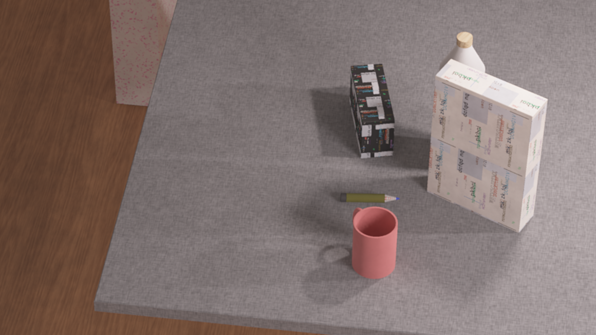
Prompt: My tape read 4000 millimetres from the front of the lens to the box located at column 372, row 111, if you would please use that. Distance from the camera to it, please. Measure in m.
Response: Using the given value, 4 m.

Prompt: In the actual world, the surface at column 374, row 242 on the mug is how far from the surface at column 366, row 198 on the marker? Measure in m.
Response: It comes to 0.22 m.

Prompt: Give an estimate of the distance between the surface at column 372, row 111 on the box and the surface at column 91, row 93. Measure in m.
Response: I get 1.46 m.

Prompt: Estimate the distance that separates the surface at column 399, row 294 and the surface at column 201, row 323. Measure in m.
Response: I get 1.03 m.

